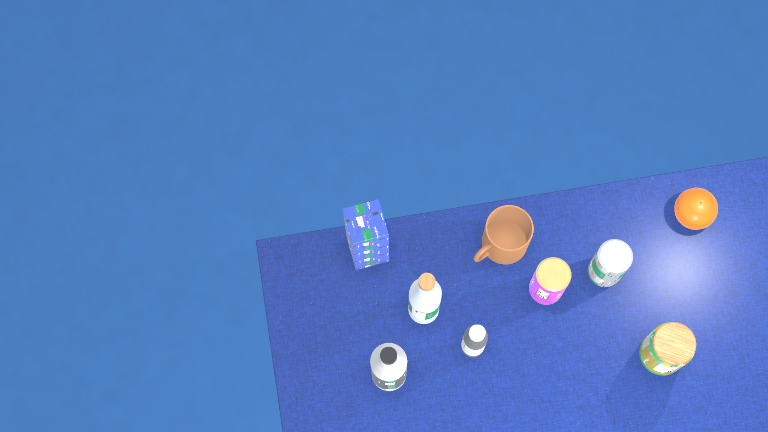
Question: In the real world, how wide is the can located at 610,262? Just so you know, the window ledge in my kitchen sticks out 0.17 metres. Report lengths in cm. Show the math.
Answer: Depth ~ 210.0 cm
Edges: (596, 253), (624, 272)
Span in the image = sqrt((624 - 596)**2 + (272 - 253)**2) = 34 px
Focal length ~ 1130 px
Physical span = depth * span in the image / focal length = 210.0 * 34 / 1130 = 6.3 cm
